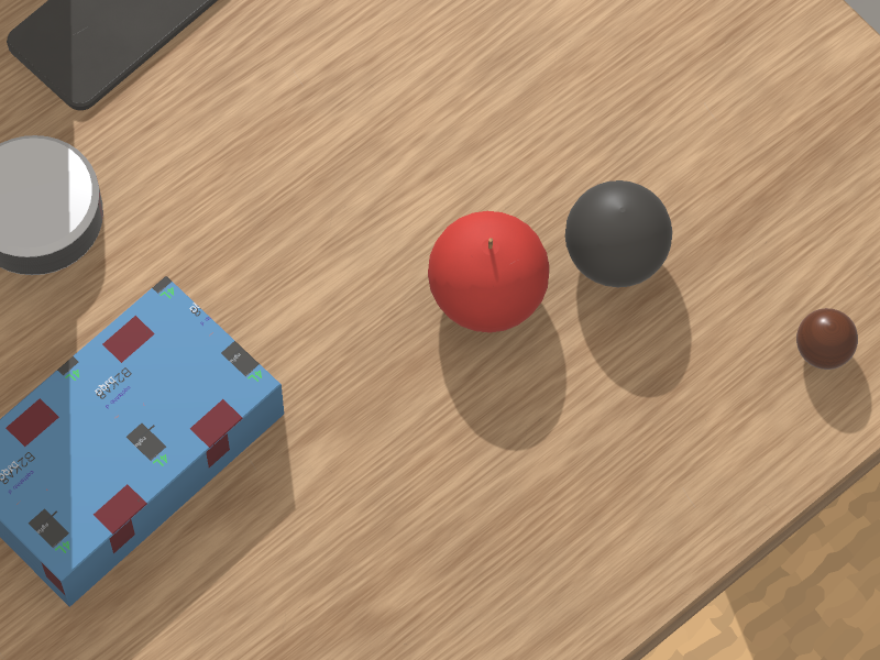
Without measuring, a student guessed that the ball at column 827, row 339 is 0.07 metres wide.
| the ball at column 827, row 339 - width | 0.04 metres |
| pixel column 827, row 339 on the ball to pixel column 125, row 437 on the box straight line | 0.43 metres |
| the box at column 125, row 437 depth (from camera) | 1.66 metres |
